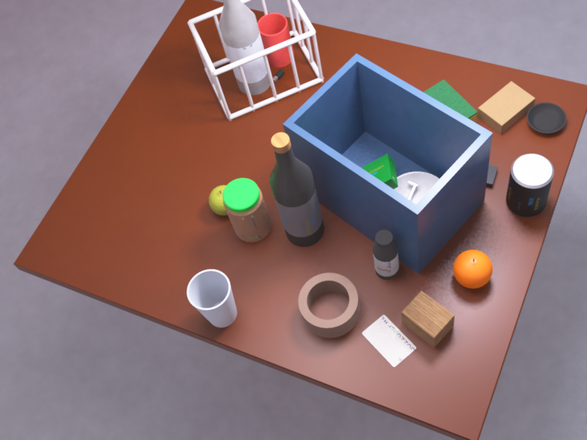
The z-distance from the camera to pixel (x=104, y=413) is 2.15 m.
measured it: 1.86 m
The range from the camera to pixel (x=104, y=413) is 1.86 m.
